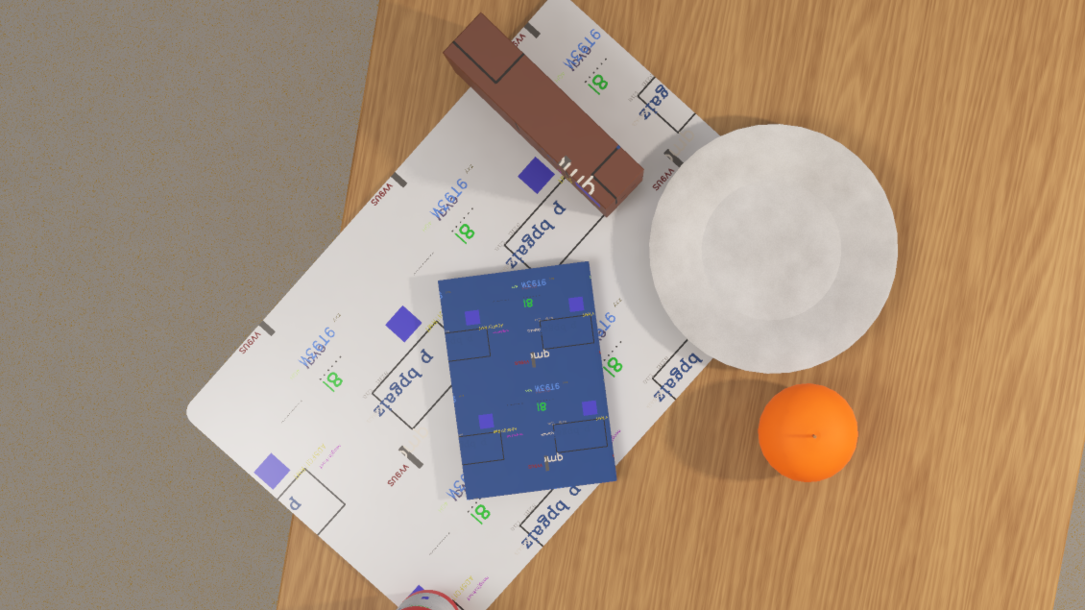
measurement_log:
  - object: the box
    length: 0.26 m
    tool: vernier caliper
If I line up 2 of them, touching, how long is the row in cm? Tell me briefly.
It works out to 52 cm.
